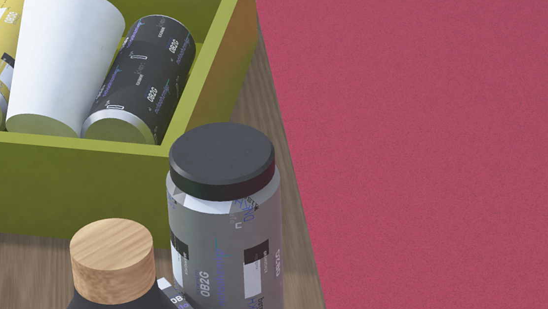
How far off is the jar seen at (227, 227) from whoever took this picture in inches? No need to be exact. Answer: Depth: 36 in.
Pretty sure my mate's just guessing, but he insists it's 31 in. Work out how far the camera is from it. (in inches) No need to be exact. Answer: Close to 36 in.
